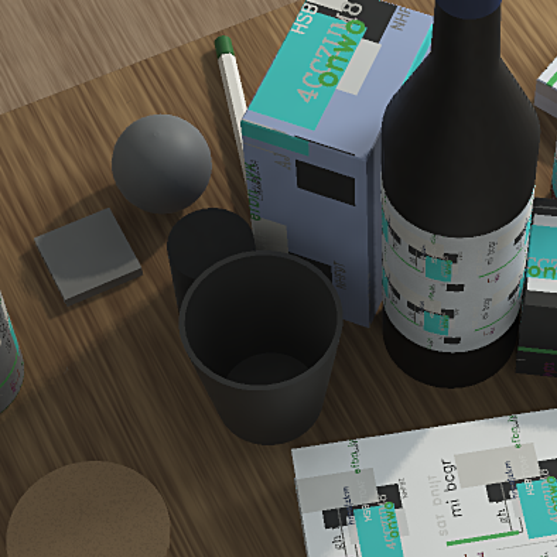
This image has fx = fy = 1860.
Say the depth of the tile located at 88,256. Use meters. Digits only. 1.057
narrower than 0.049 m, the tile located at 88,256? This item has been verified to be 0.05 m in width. No
